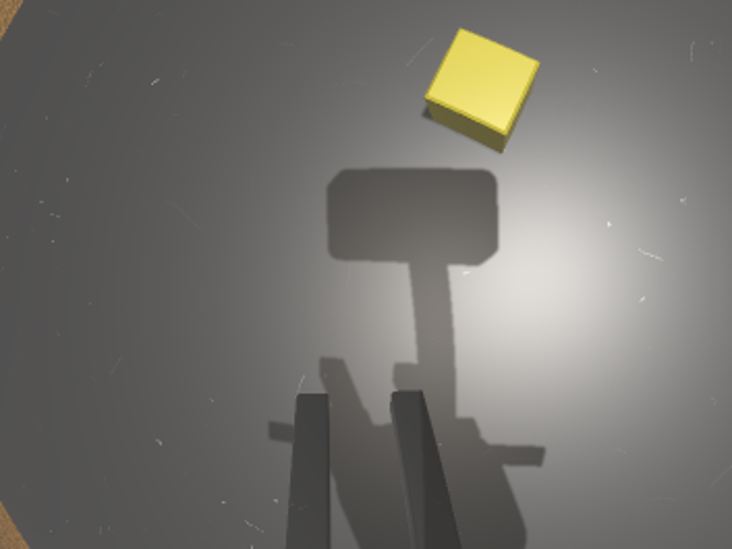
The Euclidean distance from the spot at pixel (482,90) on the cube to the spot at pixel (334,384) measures 0.136 m.
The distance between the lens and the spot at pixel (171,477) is 0.221 m.
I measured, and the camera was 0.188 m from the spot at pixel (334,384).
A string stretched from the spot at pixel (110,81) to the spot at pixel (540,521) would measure 0.342 m.
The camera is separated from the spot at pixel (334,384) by 0.188 m.
